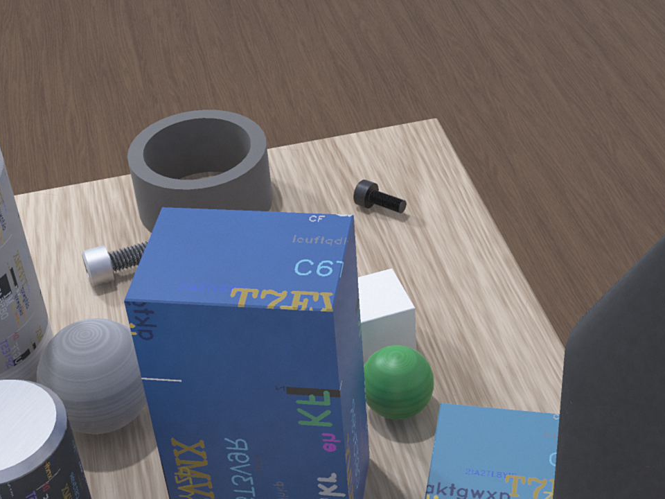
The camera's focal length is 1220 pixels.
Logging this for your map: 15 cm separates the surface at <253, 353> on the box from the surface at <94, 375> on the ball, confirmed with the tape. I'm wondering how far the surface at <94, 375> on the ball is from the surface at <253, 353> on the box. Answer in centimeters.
15 cm
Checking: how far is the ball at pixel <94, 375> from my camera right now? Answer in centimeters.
about 65 cm
